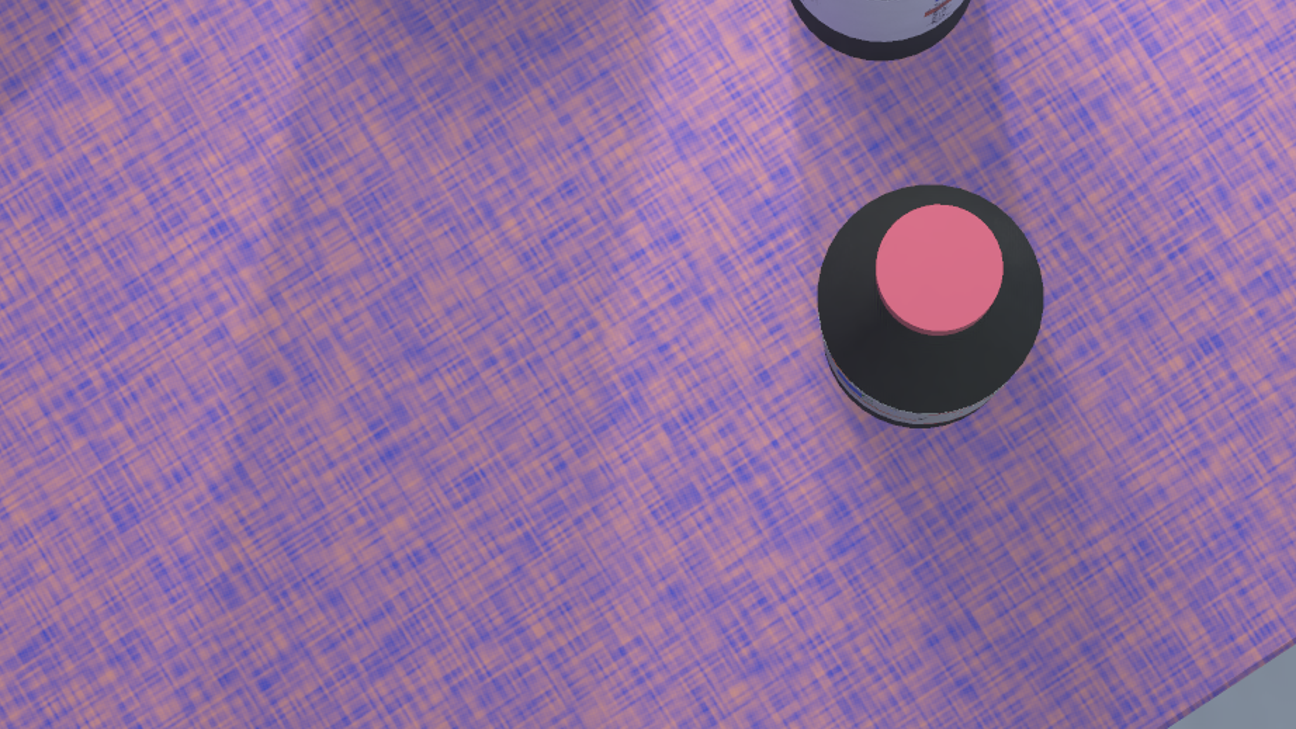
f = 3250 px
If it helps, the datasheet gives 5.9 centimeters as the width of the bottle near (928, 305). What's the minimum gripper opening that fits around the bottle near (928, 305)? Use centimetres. The answer is 5.9 centimeters.
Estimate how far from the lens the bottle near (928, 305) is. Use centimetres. 77 centimeters from the camera.
